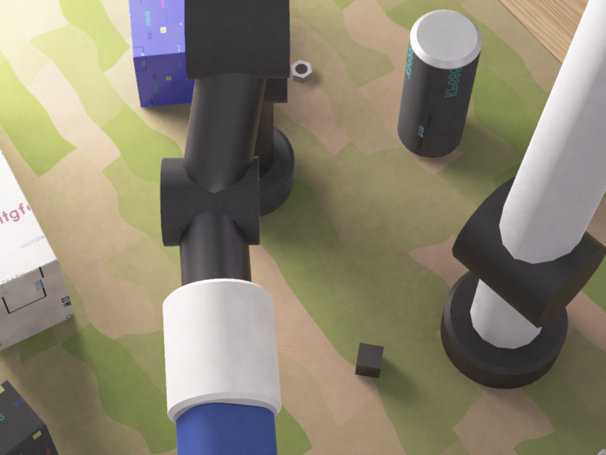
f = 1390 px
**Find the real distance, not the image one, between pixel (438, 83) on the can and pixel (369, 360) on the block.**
about 210 mm

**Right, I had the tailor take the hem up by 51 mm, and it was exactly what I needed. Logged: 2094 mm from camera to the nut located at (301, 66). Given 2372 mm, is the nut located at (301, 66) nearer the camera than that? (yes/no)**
yes

